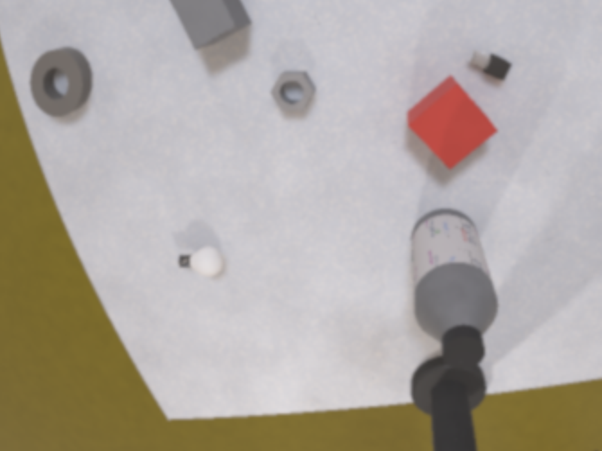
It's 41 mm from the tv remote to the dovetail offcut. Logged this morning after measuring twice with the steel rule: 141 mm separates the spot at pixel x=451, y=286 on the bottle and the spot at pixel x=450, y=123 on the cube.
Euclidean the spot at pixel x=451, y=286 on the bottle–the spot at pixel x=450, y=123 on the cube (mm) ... 141
